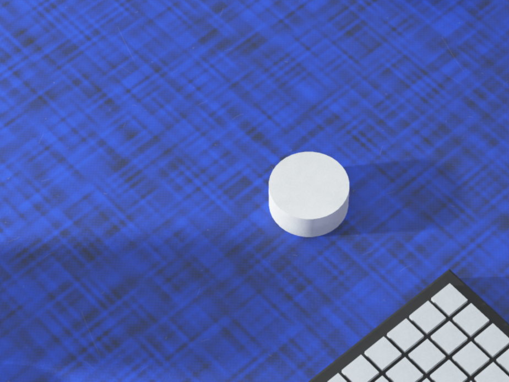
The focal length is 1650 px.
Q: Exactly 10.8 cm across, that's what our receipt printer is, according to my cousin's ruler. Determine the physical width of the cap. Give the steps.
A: Distance ≈ 107.0 cm
Edges: (269, 194), (348, 194)
Size in the image = 348 − 269 = 79 px
Real size = distance × size in the image ÷ focal length = 107.0 × 79 ÷ 1650 = 5.1 cm
